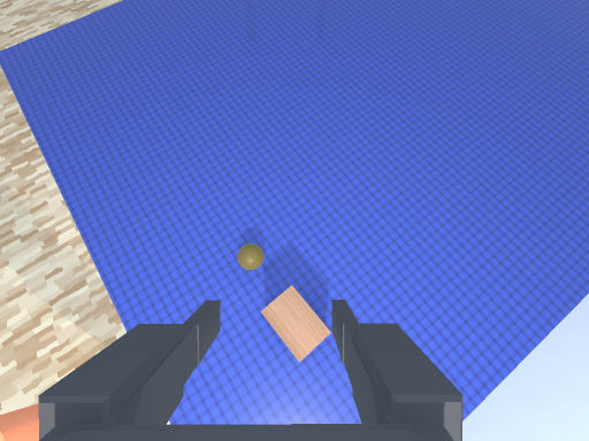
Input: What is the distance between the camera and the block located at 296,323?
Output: 36.9cm.
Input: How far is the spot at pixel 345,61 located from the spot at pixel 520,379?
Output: 101.1cm.
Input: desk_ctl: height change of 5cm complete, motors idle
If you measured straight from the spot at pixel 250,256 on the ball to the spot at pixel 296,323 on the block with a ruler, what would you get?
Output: 12.5cm.
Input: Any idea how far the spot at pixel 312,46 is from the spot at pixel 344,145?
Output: 28.3cm.
